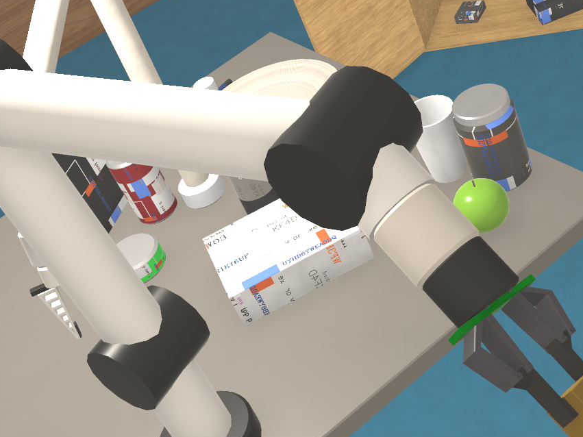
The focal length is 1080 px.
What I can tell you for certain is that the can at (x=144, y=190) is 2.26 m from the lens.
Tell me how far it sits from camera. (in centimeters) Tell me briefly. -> 226cm.
